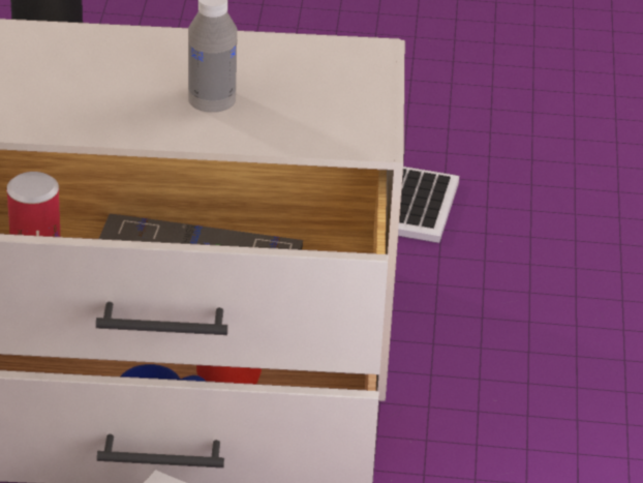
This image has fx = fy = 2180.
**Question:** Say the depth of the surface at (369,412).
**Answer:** 2.24 metres

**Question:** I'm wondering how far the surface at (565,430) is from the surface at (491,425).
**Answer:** 0.08 metres

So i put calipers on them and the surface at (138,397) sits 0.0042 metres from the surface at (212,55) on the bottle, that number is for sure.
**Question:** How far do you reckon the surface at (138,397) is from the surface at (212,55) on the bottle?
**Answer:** About 0.36 metres, going by the photo. Is 0.0042 metres a typo?

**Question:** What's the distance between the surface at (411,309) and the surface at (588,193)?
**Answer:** 0.34 metres

